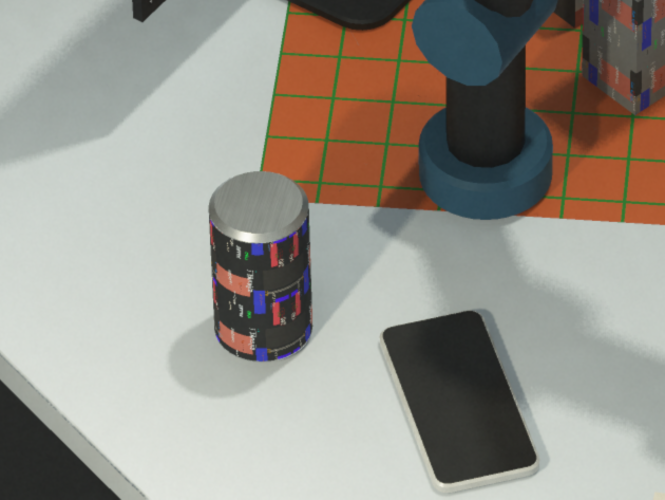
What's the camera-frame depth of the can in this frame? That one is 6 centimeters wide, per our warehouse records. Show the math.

True span ≈ 6.0 cm (your figure)
Edges: (212, 268), (310, 265)
Span in pixels = √((310 - 212)² + (268 - 265)²) = 98 px
Focal length ≈ 5520 px
Depth = focal length × true span / span in pixels = 5520 × 6.0 / 98 = 338.0 cm
